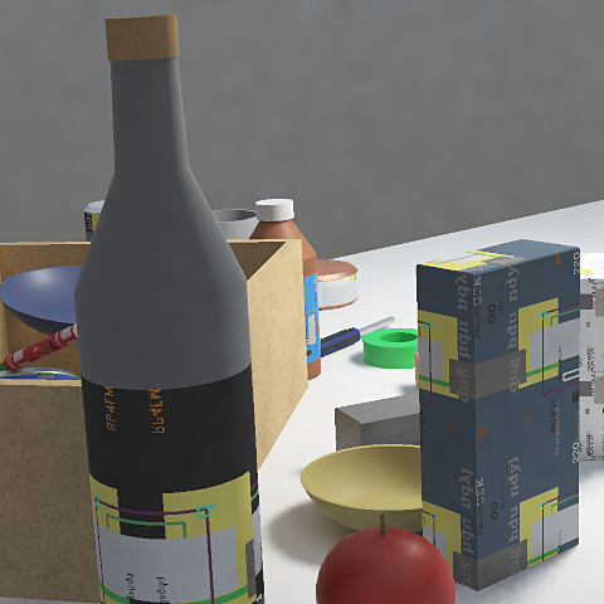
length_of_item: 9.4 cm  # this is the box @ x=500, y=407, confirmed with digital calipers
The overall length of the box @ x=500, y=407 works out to 9.4 cm.
